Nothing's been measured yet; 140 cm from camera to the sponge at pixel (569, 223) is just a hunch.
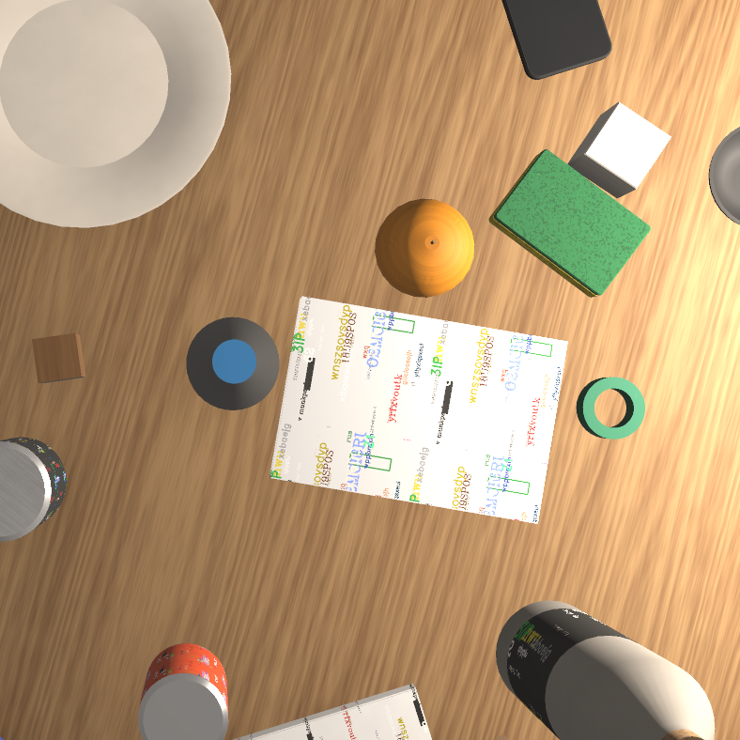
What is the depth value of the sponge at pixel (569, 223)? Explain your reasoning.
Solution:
Real size ≈ 7.4 cm
Edges: (542, 260), (597, 187)
Size in pixels = √((597 - 542)² + (260 - 187)²) = 91 px
Focal length ≈ 1280 px
Depth = focal length · real size / size in pixels = 1280 · 7.4 / 91 = 104.1 cm
